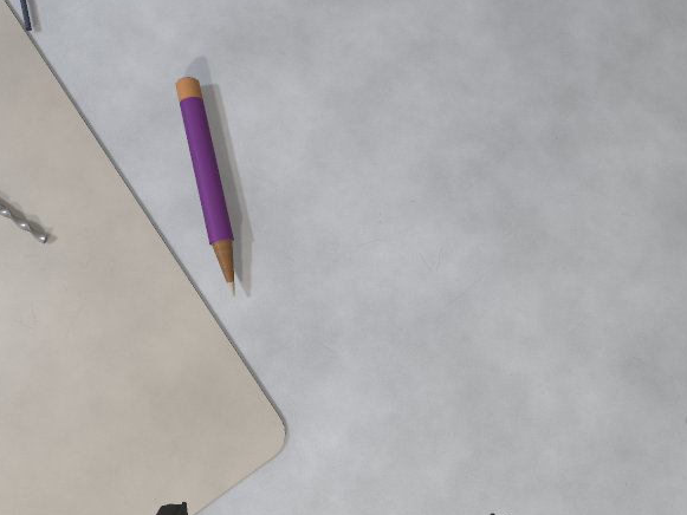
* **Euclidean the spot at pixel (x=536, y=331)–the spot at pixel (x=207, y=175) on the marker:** 22.9 cm.
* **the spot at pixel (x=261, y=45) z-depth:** 33.9 cm.
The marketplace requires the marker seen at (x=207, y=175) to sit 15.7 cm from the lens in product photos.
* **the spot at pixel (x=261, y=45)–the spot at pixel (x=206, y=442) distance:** 25.8 cm.
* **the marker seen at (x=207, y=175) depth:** 31.1 cm.
